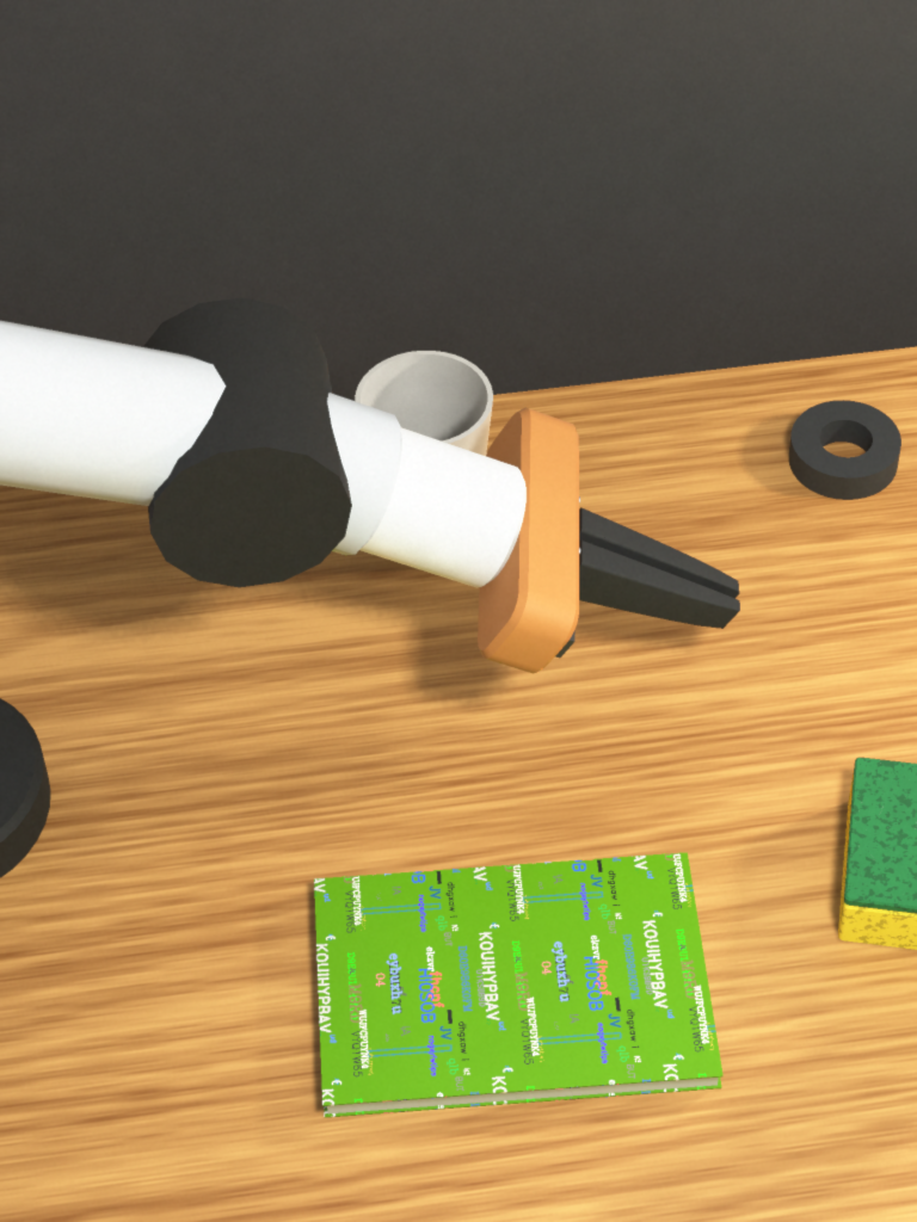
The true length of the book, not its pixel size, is 0.2 meters.
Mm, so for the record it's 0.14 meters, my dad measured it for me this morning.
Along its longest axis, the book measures 0.14 meters.
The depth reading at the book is 0.88 meters.
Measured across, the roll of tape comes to 0.05 meters.
